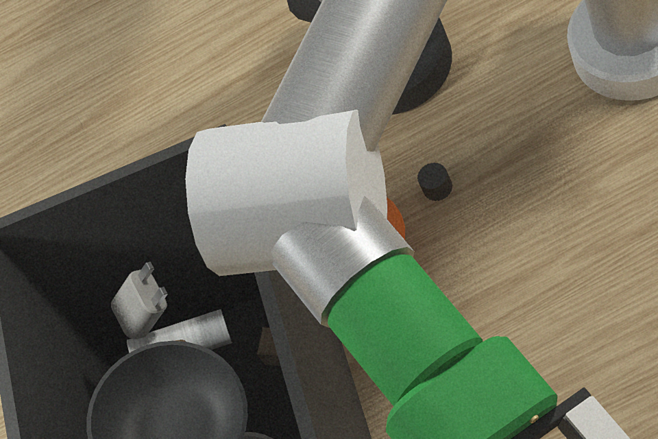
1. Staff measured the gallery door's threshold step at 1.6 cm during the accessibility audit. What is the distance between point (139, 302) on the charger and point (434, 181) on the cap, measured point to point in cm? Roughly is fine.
about 28 cm
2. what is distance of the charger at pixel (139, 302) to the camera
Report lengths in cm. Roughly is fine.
about 111 cm
